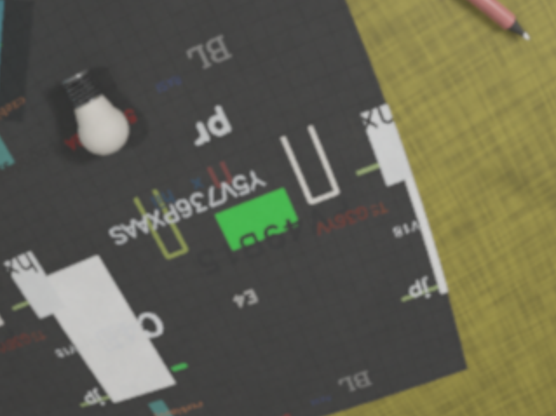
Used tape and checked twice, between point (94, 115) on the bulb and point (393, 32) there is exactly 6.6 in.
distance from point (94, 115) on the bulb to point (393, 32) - 6.6 in
